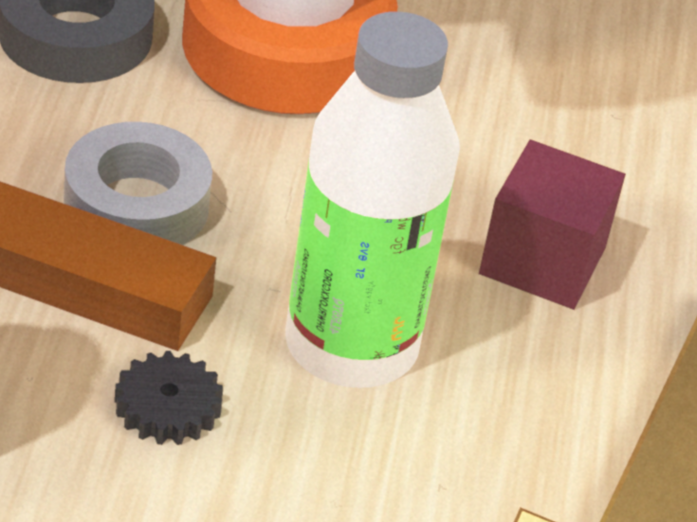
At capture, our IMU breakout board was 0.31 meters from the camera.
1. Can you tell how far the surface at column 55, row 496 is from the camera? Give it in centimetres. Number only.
73.8
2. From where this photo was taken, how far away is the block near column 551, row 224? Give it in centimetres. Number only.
81.1
